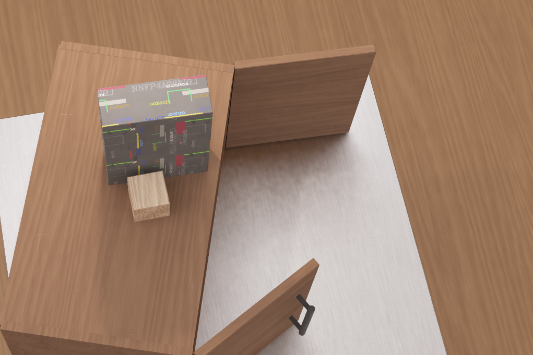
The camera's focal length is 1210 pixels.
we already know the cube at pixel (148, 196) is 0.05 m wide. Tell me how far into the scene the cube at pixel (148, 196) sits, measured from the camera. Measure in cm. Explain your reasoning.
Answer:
Physical size ~ 5.0 cm (from the question)
Edge pixels: (129, 199), (167, 192)
Apparent size = sqrt((167 - 129)**2 + (199 - 192)**2) = 39 px
Depth = focal length * physical size / apparent size = 1210 * 5.0 / 39 = 155.1 cm
